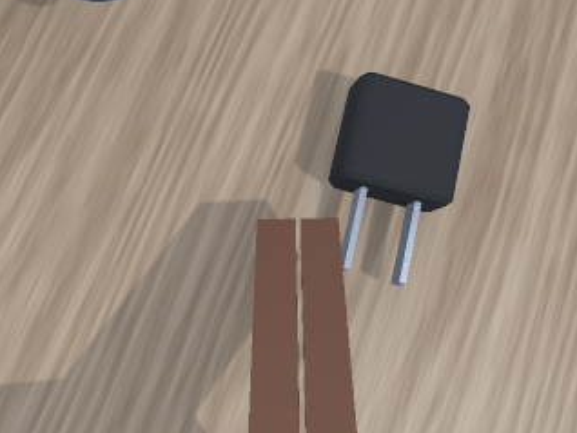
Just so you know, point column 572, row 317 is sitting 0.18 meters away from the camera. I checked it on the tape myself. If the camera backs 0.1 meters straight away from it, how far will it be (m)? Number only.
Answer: 0.28
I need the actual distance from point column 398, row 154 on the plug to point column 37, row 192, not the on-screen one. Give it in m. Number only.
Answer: 0.081
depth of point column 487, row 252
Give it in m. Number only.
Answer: 0.179
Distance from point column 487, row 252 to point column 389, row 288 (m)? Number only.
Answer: 0.026
